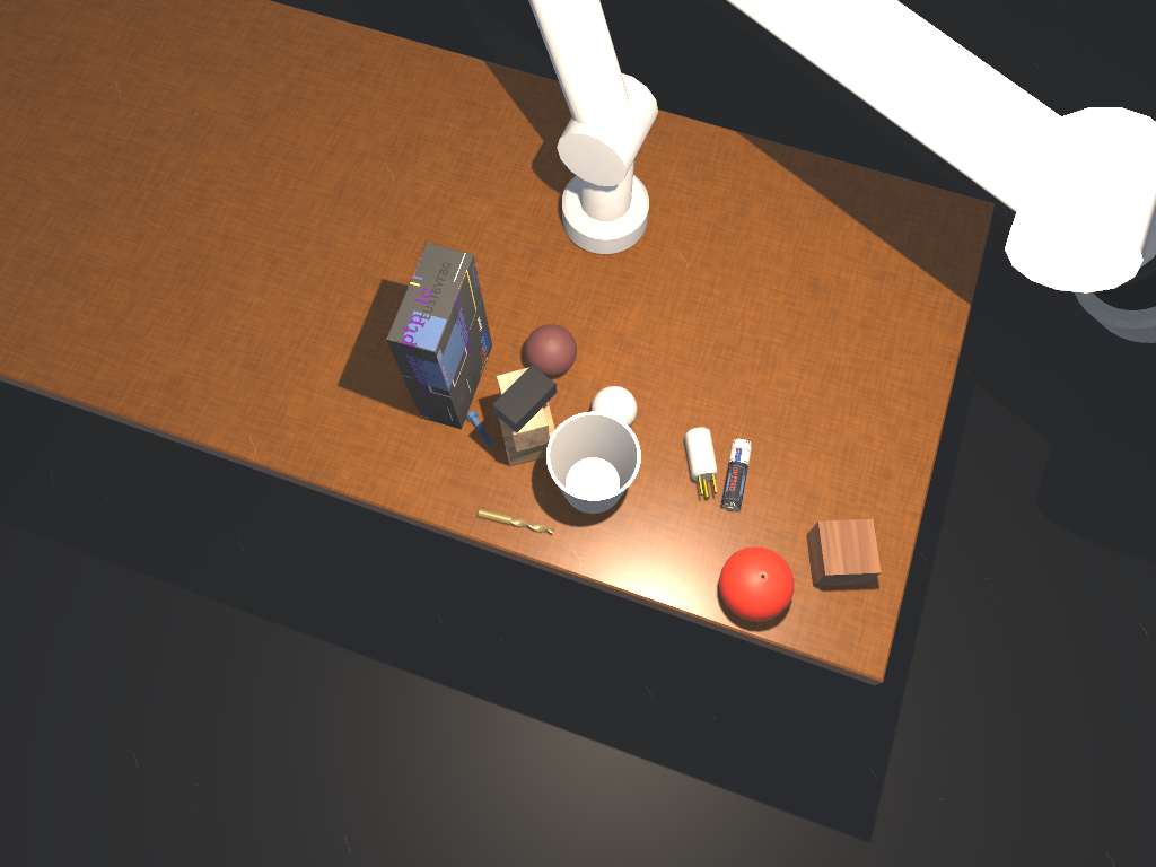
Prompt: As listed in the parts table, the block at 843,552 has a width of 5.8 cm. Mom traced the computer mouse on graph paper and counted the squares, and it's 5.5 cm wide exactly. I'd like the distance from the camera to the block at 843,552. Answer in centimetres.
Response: 84.4 cm from the camera.

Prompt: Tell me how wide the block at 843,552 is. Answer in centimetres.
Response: From what you told me, 5.8 cm.

